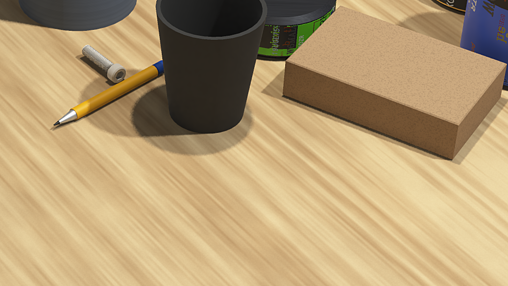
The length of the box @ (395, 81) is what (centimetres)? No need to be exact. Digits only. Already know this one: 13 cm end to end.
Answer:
13
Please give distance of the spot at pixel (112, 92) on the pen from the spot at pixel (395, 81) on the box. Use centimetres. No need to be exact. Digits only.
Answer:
19
